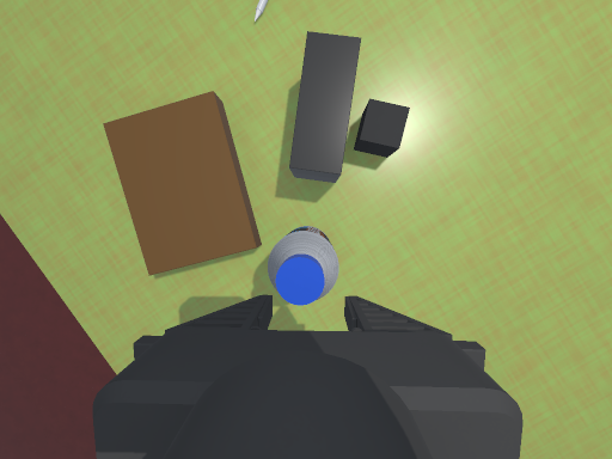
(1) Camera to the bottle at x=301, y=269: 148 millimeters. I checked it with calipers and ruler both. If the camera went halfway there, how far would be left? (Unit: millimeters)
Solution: That would be 74 millimeters.
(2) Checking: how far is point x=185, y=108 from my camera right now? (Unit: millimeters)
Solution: The depth is 241 millimeters.
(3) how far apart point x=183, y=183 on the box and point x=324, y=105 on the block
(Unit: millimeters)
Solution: Straight line: 157 millimeters.
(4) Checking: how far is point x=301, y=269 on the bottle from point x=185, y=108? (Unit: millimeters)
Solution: It comes to 208 millimeters.
